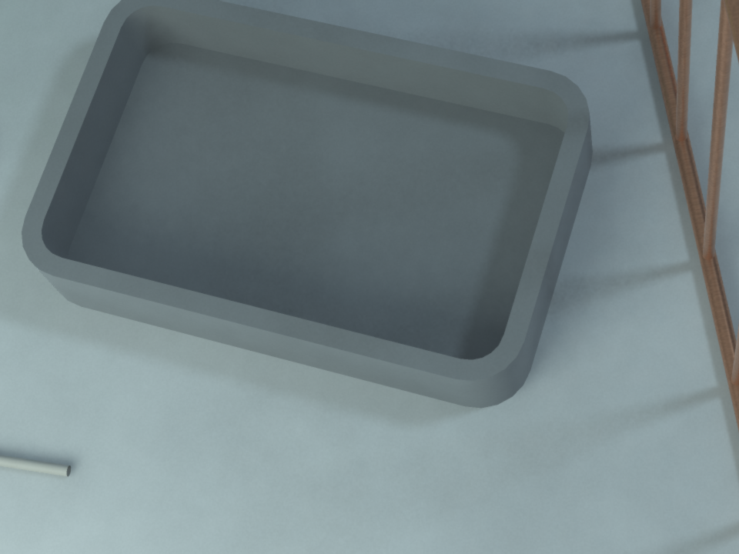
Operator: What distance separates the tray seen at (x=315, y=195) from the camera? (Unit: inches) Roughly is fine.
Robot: Around 24 inches
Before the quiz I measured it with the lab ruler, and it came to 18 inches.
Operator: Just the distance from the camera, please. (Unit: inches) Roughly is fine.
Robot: 18 inches
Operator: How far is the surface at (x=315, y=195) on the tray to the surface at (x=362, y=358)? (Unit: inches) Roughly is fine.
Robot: Around 2 inches
